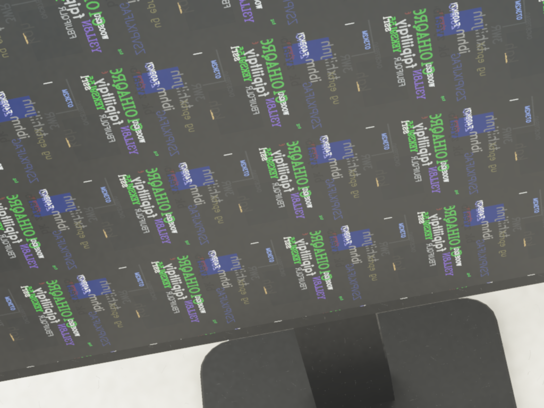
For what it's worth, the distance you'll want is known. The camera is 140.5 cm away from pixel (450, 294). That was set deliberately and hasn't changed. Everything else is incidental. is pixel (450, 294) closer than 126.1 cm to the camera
No.
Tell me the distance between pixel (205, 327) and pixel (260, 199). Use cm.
Approx. 16.7 cm.
